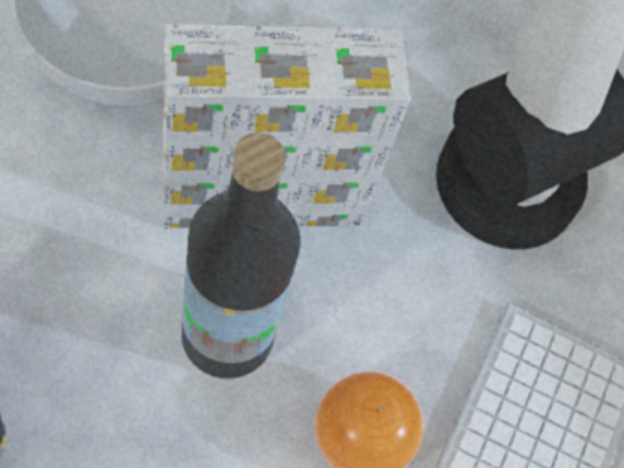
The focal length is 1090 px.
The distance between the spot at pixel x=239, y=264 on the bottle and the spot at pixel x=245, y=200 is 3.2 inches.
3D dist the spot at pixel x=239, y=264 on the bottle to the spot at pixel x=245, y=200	3.2 inches
